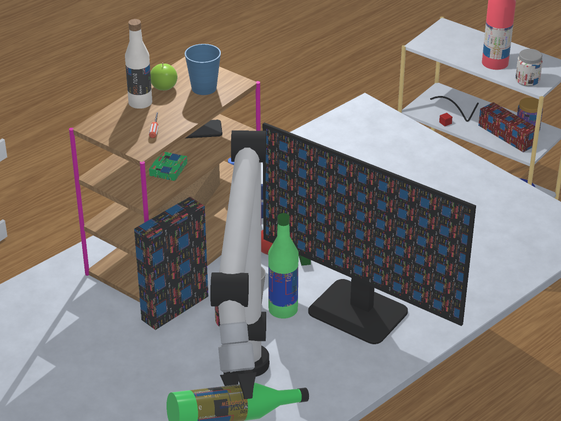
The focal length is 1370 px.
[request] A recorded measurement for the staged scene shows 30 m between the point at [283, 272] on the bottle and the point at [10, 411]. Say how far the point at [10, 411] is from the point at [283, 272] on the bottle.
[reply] I think there's been a mix-up: it looks like 0.74 m, not 30 m.
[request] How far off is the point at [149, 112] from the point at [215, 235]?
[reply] Estimated: 0.48 m.
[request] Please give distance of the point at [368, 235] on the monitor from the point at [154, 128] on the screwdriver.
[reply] My estimate is 0.59 m.
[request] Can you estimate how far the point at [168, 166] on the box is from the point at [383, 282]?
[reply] The distance is about 0.61 m.
